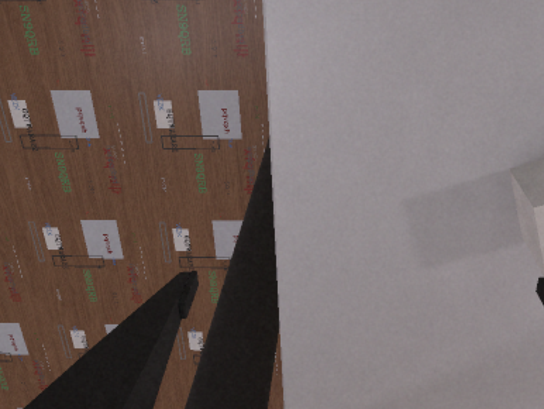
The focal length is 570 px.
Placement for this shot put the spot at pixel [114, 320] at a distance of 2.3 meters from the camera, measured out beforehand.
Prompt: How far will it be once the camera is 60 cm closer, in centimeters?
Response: 170 cm.

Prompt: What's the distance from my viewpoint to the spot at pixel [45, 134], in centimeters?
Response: Around 195.5 cm.

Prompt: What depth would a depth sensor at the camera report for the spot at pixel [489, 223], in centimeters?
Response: Around 56.8 cm.

